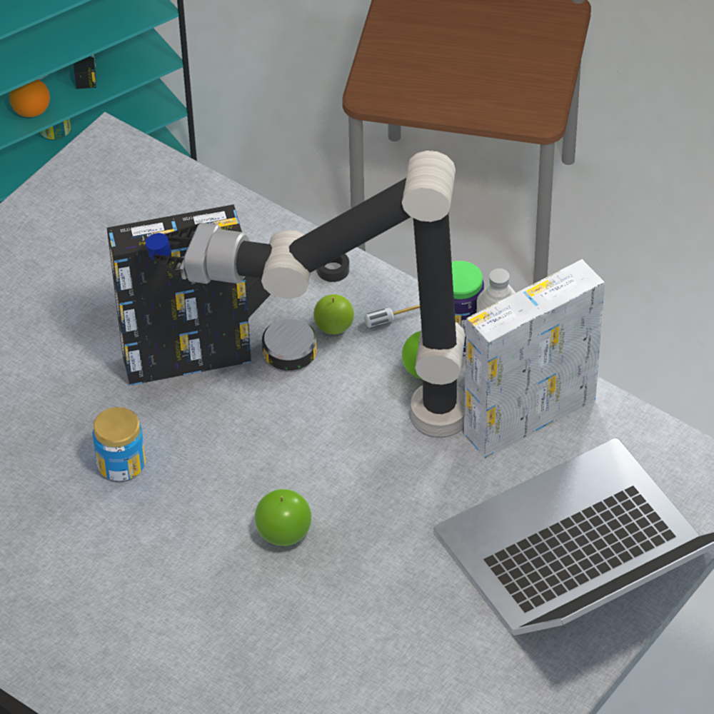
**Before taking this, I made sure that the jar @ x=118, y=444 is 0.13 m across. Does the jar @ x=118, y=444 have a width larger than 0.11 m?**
yep

